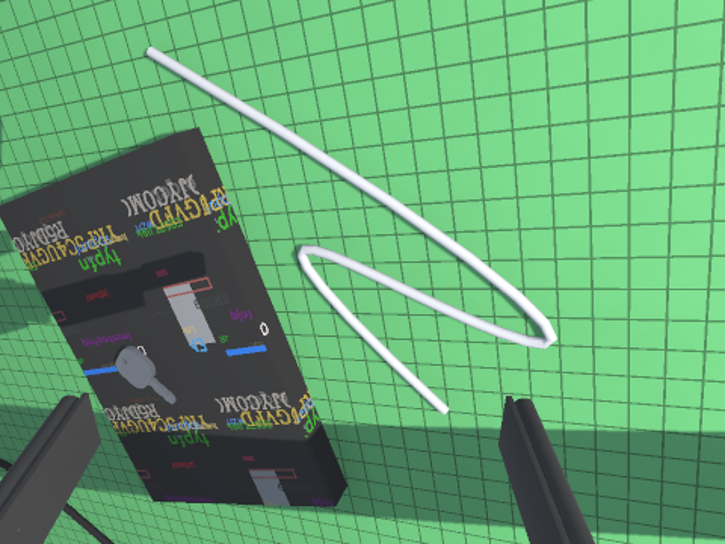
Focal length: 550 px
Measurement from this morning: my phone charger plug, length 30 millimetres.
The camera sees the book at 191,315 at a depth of 296 millimetres.
